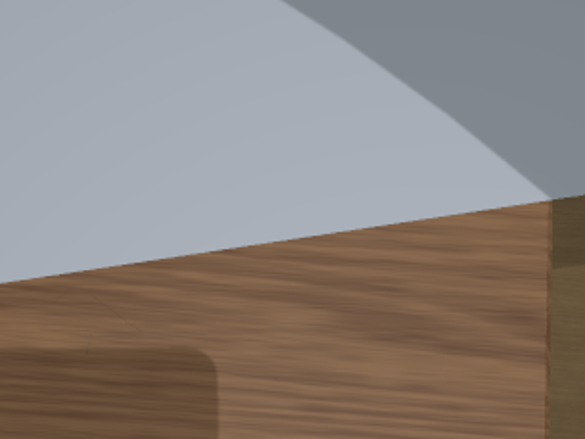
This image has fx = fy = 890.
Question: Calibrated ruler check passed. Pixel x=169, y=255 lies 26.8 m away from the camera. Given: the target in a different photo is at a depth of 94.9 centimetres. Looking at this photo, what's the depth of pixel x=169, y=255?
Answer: About 26.8 centimetres, going by the photo. Is 26.8 m a typo?

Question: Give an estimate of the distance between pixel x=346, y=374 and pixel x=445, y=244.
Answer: 4.9 centimetres

